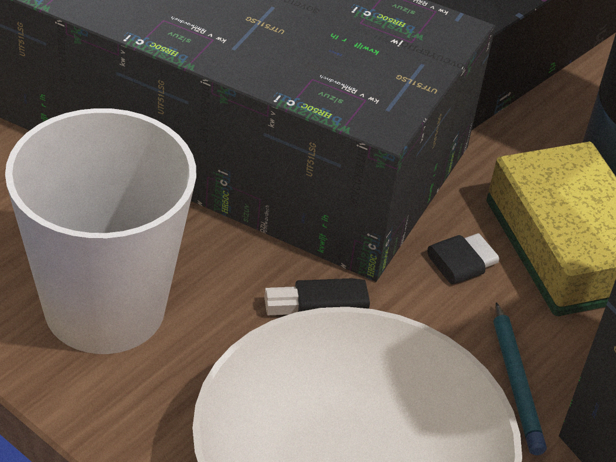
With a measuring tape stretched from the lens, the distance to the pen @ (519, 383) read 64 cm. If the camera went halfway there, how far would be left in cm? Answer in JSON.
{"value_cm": 32}
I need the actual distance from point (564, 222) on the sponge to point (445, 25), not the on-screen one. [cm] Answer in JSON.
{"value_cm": 11.5}
